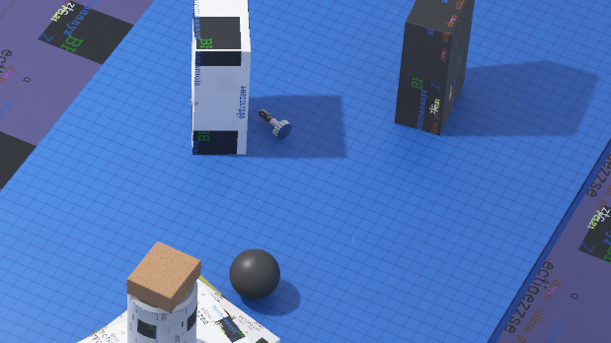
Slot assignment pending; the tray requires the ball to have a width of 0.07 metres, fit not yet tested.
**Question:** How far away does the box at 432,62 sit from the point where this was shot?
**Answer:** Somewhere near 3.07 metres.

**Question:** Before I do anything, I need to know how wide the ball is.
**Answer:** About 0.05 metres.

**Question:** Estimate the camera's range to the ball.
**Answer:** Somewhere near 2.94 metres.

